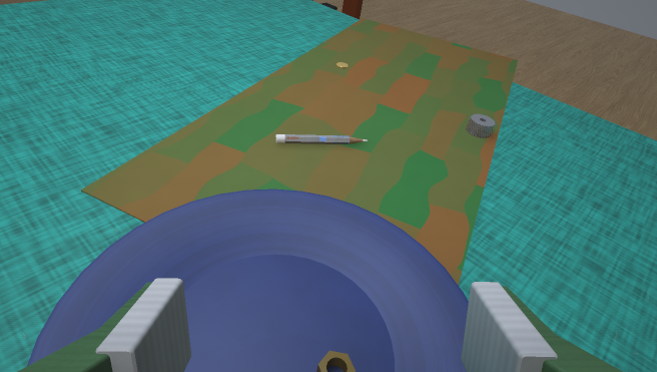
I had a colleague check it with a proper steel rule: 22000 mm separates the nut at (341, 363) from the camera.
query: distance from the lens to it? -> That 22000 mm doesn't fit this picture. I'd estimate 235 mm.
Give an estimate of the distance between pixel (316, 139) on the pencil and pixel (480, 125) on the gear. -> 205 mm
